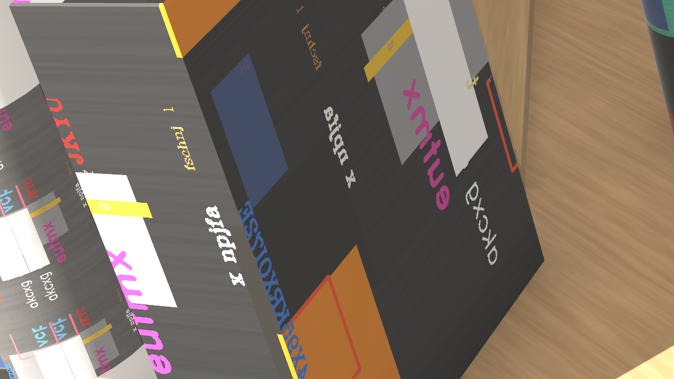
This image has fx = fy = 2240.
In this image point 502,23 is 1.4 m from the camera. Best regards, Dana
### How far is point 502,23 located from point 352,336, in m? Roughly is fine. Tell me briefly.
0.42 m

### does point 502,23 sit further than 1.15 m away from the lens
yes

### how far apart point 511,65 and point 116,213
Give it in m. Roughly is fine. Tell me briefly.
0.43 m

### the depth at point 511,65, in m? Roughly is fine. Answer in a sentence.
That's 1.35 m.

